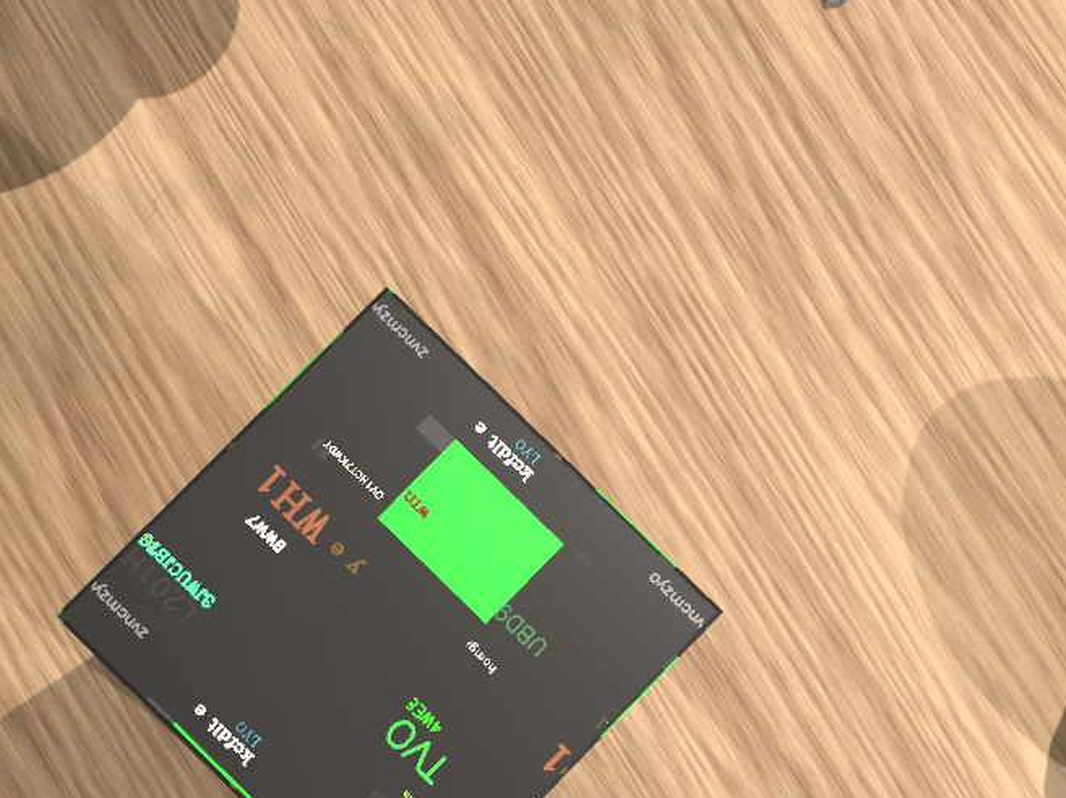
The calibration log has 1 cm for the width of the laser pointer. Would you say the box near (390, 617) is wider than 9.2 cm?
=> Nope
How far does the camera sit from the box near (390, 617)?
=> 34.4 cm
